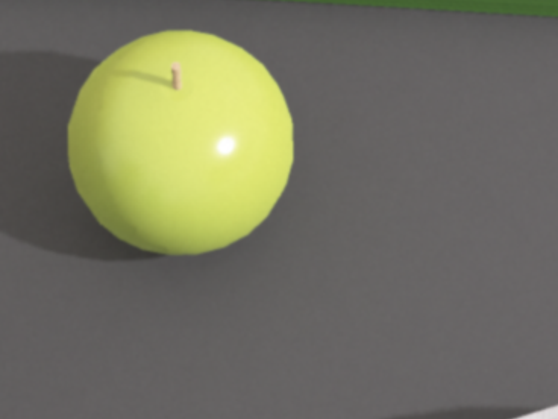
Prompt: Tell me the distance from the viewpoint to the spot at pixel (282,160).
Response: About 0.777m.

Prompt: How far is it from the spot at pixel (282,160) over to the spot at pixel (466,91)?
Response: About 0.079m.

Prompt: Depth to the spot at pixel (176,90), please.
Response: About 0.763m.

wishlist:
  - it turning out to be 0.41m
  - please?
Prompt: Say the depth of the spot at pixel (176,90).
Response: About 0.763m.

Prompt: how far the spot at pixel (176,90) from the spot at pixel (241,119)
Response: About 0.019m.

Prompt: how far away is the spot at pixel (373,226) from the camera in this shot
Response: About 0.808m.

